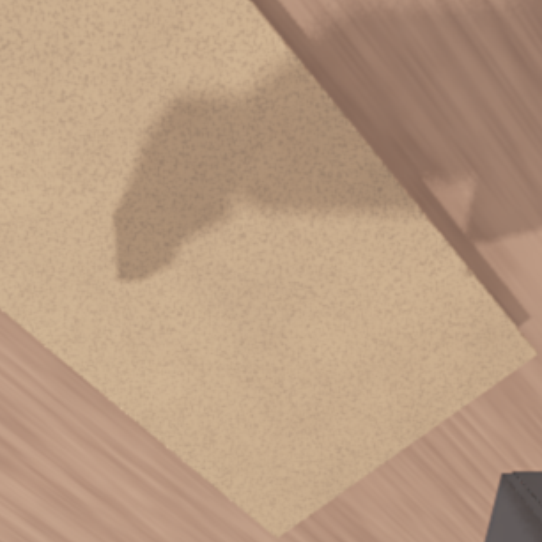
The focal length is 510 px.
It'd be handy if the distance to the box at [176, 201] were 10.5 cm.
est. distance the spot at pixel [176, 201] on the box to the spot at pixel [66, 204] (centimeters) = 3.9
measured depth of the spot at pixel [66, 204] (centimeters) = 17
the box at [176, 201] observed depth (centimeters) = 17.6
